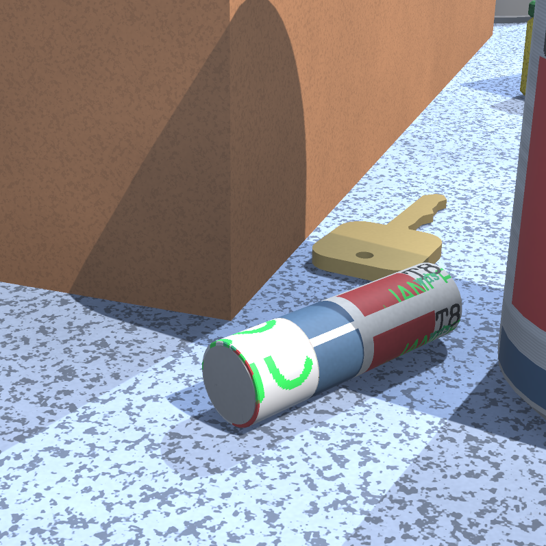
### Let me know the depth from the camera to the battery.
15.4 cm.

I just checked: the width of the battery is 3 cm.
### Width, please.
3 cm.

